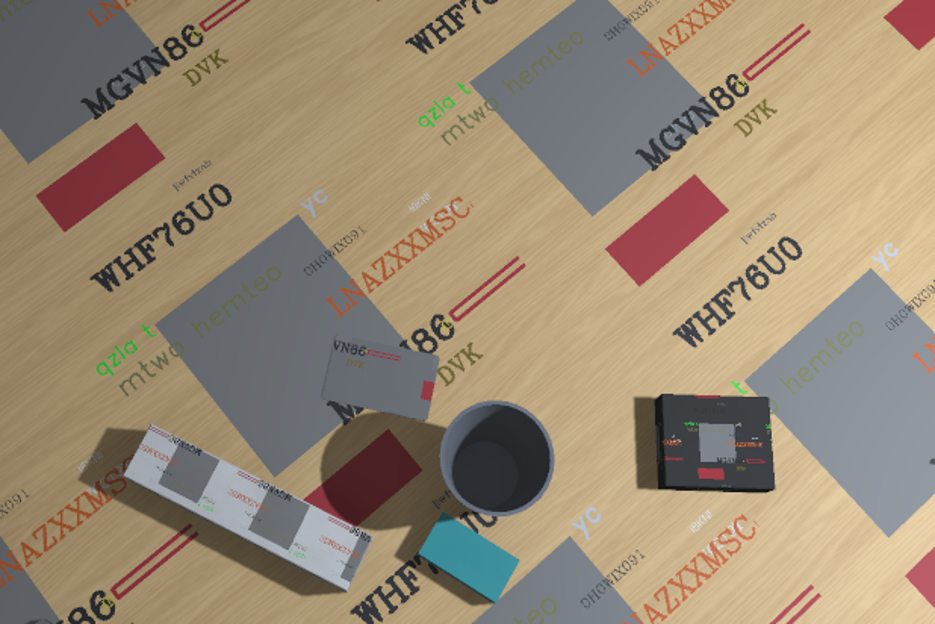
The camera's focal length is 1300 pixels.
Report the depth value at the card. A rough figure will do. 41 in
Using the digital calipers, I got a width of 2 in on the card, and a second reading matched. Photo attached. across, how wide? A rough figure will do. 2 in
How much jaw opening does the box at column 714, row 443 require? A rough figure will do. 3 in
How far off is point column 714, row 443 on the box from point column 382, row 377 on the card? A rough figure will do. 10 in
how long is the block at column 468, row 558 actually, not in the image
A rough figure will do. 3 in
